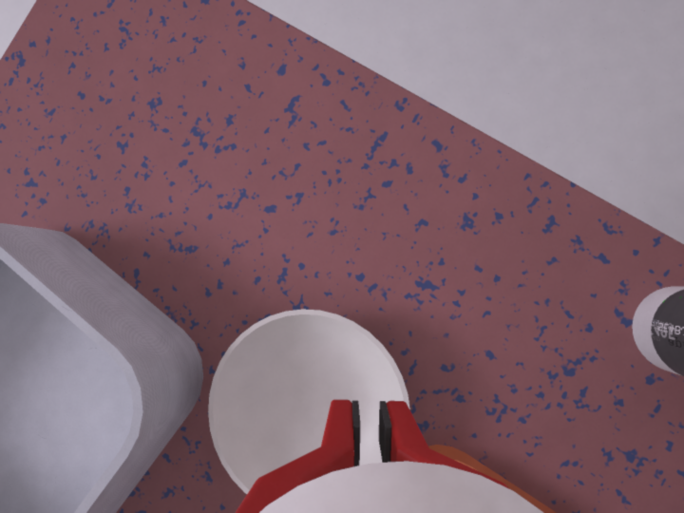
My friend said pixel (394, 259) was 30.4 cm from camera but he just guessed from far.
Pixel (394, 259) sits 23.2 cm from the camera.
